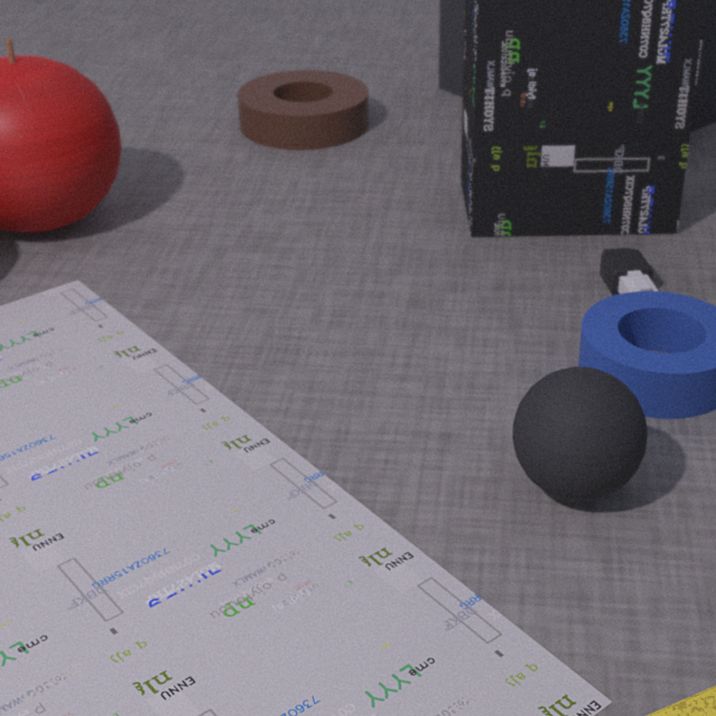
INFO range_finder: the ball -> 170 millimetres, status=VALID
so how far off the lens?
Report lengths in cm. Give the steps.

Distance from the camera ~ 17.0 cm (your figure)
So the depth is 17.0 cm.
